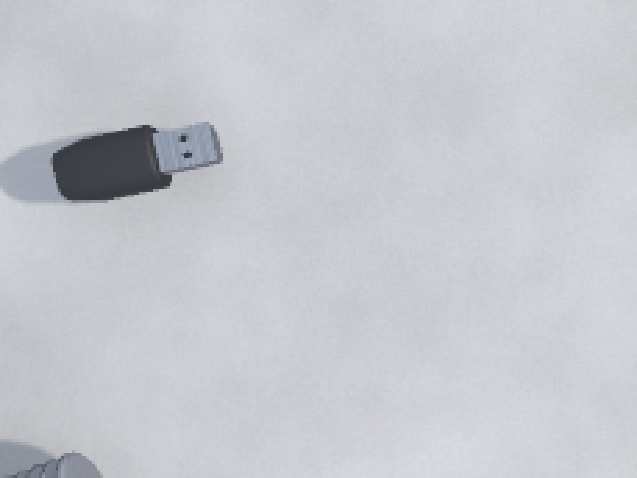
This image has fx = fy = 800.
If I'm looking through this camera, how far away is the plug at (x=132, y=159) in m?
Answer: That's 0.167 meters.
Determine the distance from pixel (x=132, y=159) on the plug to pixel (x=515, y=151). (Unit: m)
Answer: That's roughly 0.08 meters.
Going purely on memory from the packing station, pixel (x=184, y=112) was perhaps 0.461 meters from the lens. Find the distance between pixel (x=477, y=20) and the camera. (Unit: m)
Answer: Pixel (x=477, y=20) sits about 0.175 meters away.
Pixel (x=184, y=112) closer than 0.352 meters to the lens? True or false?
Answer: true
